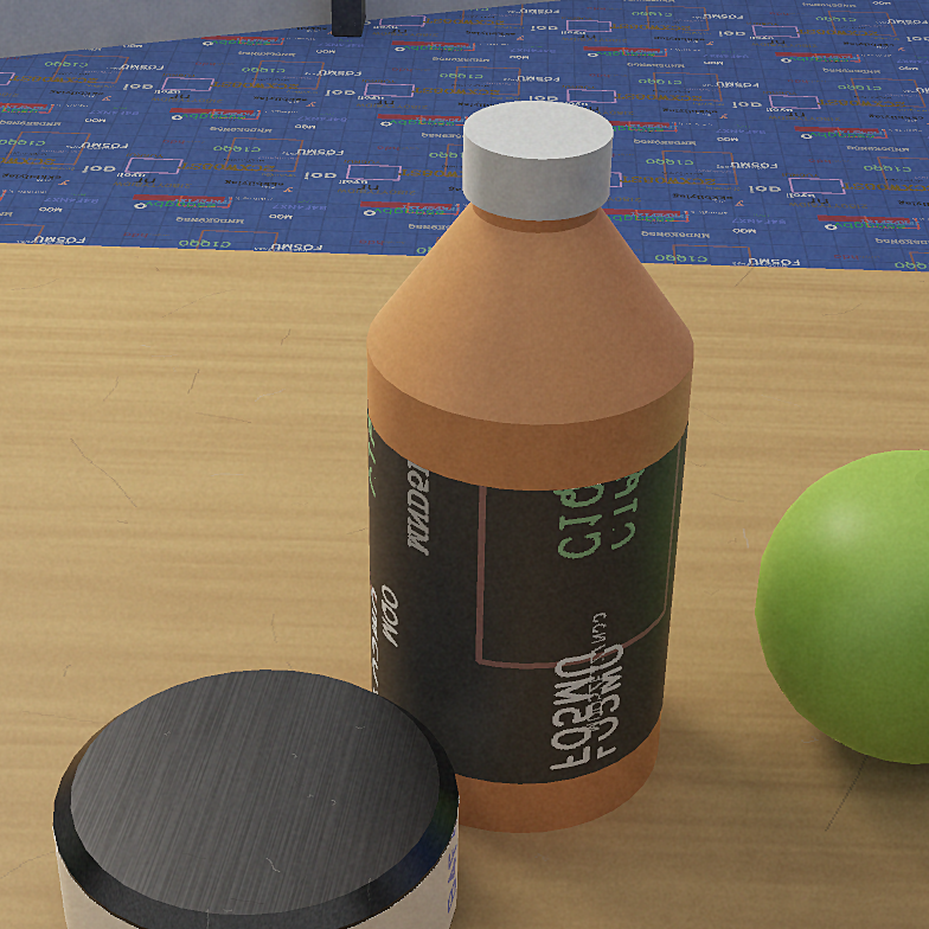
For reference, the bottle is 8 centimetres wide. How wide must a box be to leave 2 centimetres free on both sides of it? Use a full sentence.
That would be 12 centimetres.

